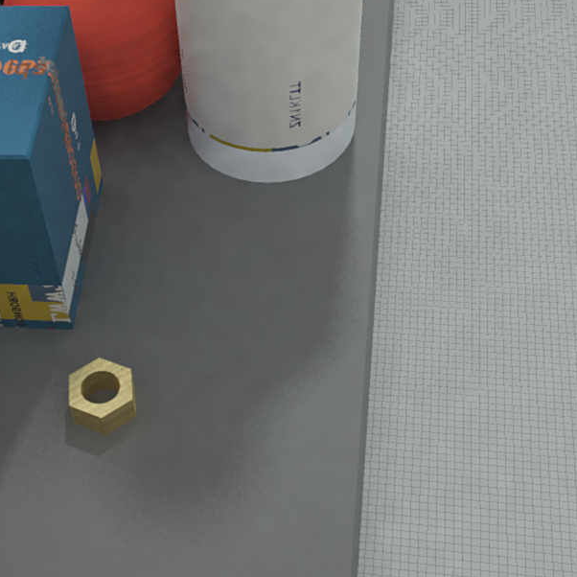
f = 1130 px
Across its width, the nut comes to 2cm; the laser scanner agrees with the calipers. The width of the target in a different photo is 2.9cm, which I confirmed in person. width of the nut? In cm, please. 2cm
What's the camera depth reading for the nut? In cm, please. about 35.1cm
